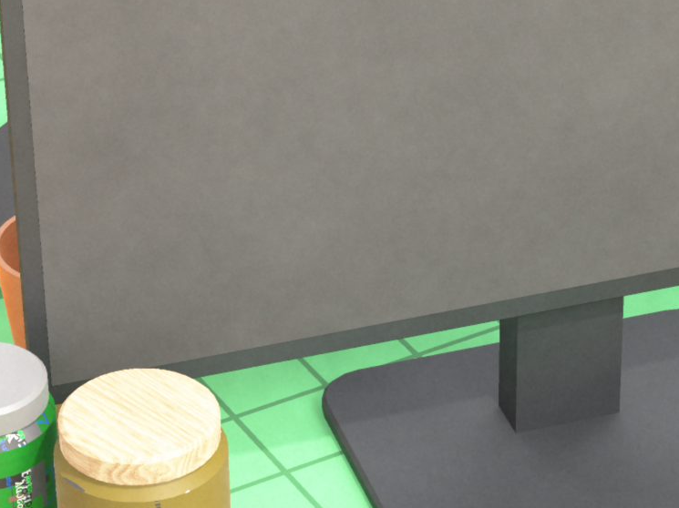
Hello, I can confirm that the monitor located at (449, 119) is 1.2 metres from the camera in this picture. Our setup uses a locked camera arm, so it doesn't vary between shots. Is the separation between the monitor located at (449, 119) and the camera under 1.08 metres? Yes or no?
no
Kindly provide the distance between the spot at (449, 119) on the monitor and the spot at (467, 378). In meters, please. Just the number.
0.17
